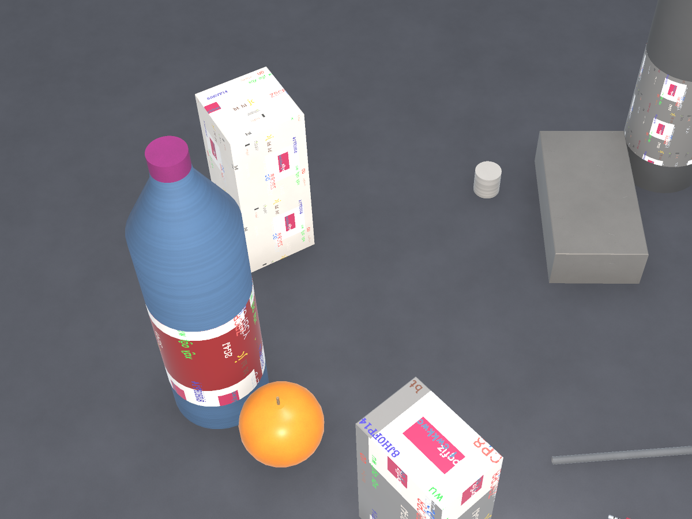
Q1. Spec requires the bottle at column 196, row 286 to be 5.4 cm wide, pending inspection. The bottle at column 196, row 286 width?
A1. ~8.5 cm.

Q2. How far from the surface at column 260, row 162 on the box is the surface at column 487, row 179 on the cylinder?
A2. ~26.6 cm.

